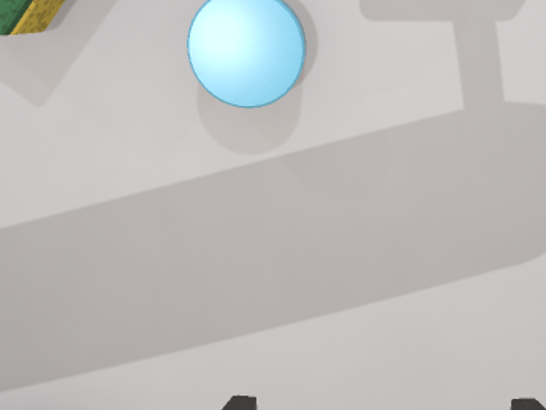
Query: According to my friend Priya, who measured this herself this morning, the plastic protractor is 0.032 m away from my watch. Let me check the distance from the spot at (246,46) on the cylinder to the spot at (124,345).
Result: 0.151 m
